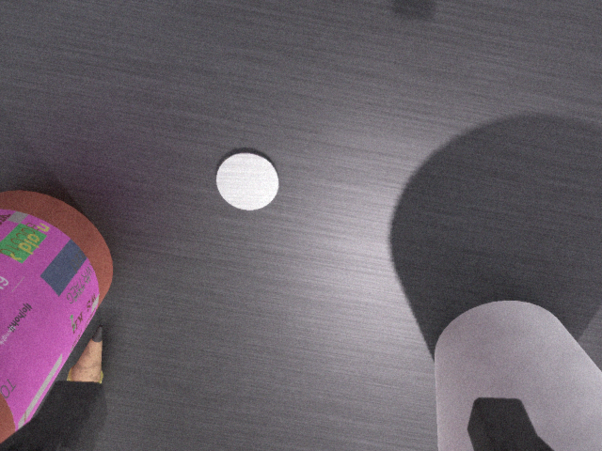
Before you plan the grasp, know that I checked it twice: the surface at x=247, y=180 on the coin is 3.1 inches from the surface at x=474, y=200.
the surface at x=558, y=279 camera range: 8.1 inches.
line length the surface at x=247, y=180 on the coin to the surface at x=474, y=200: 3.1 inches.
